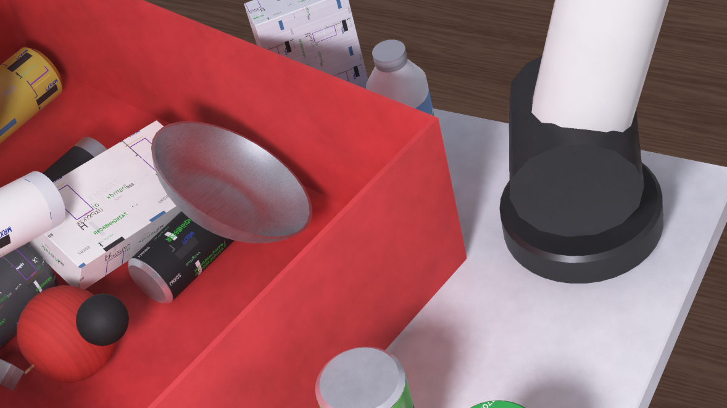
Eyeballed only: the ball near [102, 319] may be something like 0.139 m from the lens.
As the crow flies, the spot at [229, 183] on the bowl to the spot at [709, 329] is 1.186 m.
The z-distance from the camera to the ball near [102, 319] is 1.106 m.
